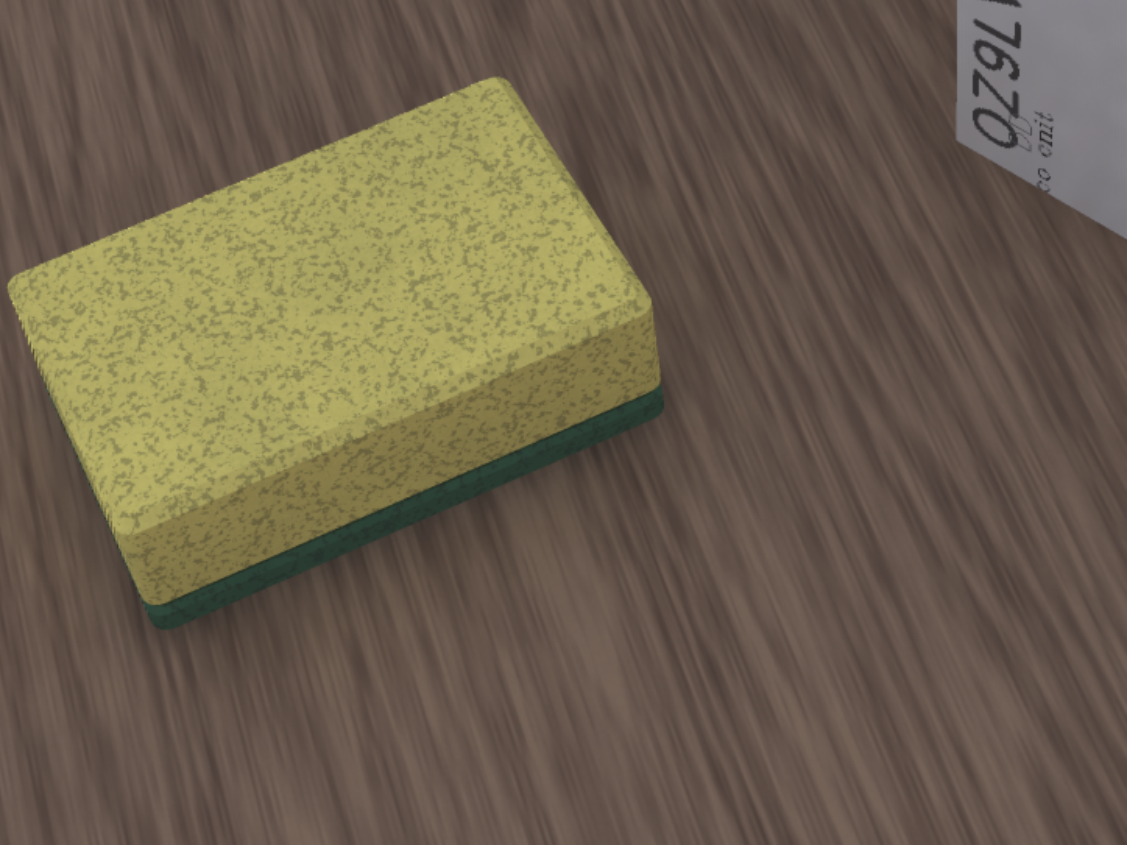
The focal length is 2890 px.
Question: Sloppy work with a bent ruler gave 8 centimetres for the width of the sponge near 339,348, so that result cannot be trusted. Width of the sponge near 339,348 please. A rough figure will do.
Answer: 6 centimetres

